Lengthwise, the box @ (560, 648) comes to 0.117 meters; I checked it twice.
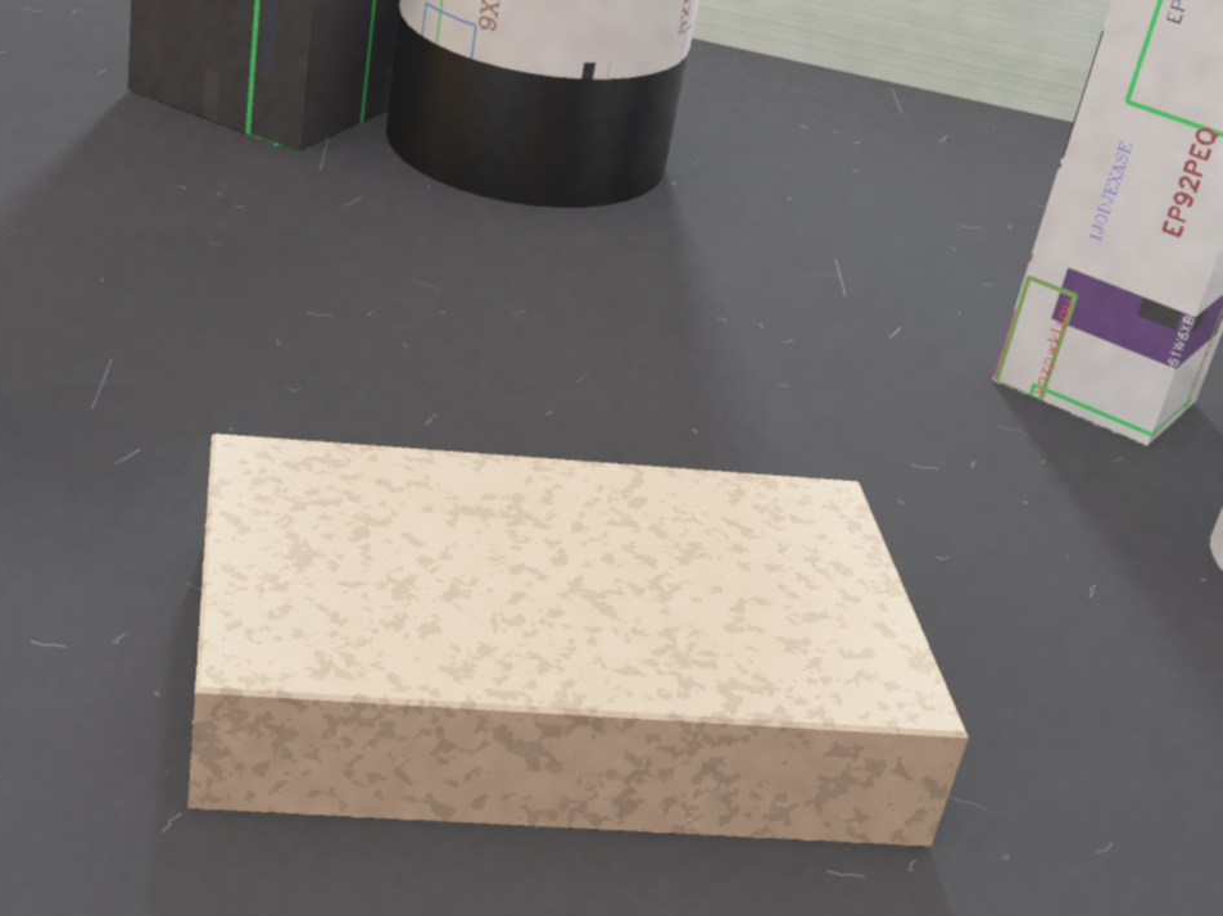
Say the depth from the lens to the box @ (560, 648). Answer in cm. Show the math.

Physical size ≈ 11.7 cm (as stated)
Opposite edges: (201, 621), (937, 668)
Size in pixels = √((937 - 201)² + (668 - 621)²) = 737 px
Focal length ≈ 2020 px
Distance = focal length × physical size / size in pixels = 2020 × 11.7 / 737 = 32.1 cm
